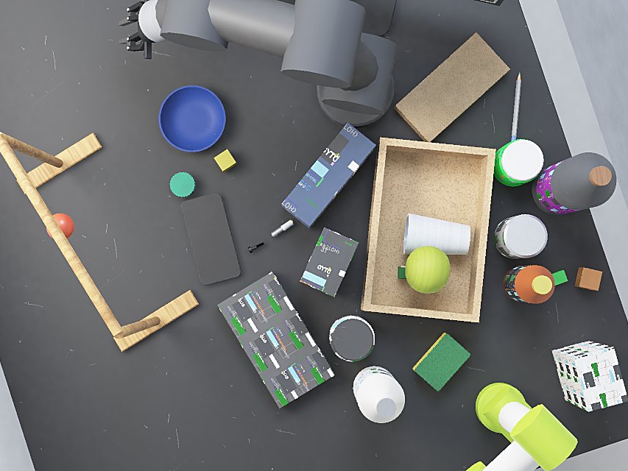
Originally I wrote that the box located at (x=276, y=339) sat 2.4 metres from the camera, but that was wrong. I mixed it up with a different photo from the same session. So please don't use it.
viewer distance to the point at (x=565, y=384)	1.99 metres
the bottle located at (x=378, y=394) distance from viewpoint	1.78 metres
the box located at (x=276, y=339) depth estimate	1.99 metres
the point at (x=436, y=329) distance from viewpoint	2.03 metres
